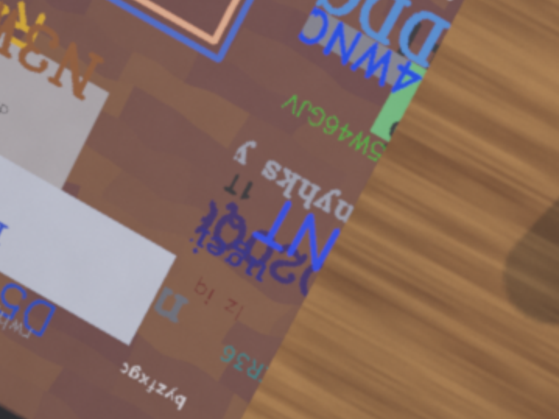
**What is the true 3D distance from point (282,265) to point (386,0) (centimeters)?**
About 8.4cm.

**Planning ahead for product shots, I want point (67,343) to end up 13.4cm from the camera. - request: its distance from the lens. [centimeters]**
I'd estimate 39cm.

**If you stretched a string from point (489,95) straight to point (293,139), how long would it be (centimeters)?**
They're about 5.8cm apart.

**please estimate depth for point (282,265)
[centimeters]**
Close to 37.4cm.

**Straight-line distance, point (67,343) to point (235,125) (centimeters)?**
Roughly 8.7cm.

